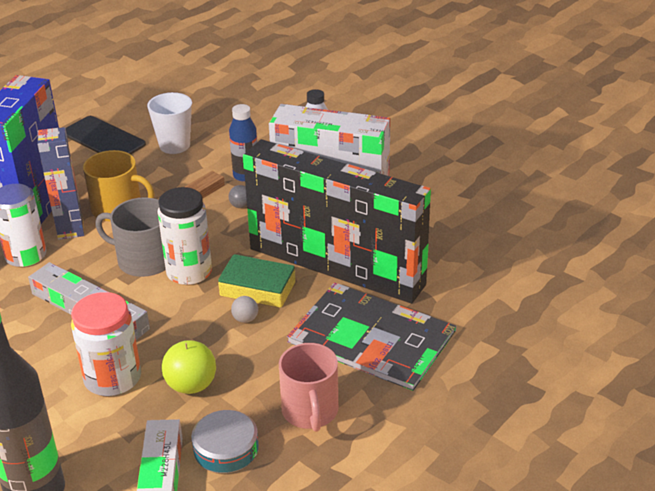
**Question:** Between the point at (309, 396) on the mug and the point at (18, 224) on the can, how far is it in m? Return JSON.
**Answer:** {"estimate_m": 0.6}

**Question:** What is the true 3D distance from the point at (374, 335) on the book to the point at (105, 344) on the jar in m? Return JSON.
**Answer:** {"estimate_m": 0.4}

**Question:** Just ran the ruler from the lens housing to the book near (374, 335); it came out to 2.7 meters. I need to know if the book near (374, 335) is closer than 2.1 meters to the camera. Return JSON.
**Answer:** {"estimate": false}

